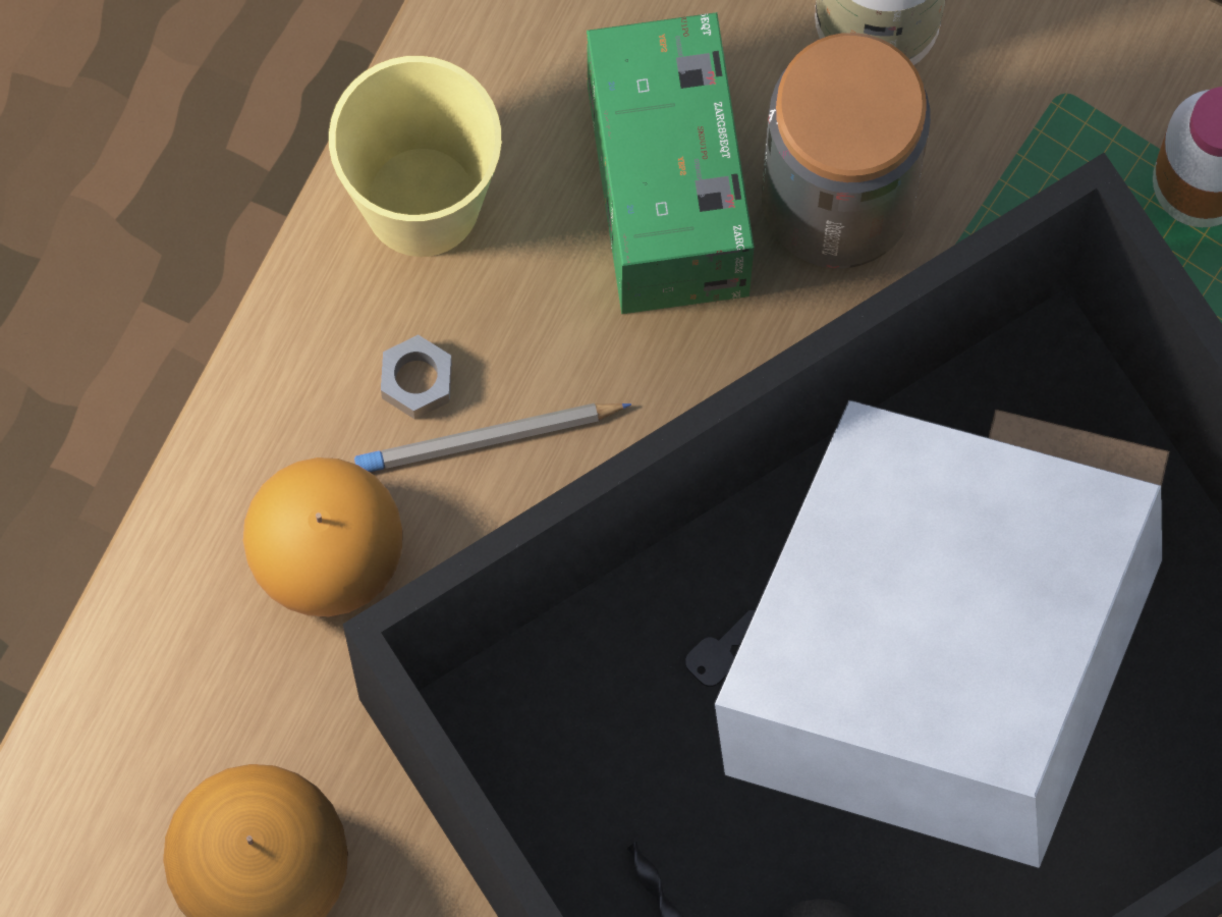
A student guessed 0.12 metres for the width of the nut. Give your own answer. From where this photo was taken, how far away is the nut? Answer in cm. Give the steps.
Real span ~ 3.2 cm
Edge pixels: (382, 374), (450, 379)
Span in pixels = sqrt((450 - 382)**2 + (379 - 374)**2) = 68 px
Focal length ~ 5540 px
Distance from the camera = focal length * real span / span in pixels = 5540 * 3.2 / 68 = 260.7 cm
